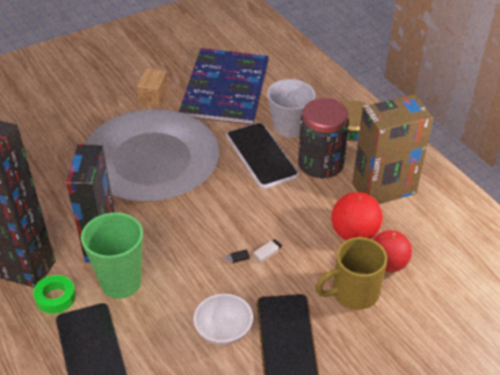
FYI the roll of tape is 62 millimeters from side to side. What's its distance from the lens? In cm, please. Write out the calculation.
Real span ≈ 6.2 cm (from the question)
Edges: (34, 294), (75, 294)
Span in pixels = 75 − 34 = 41 px
Focal length ≈ 790 px
Distance = focal length × real span / span in pixels = 790 × 6.2 / 41 = 119.5 cm
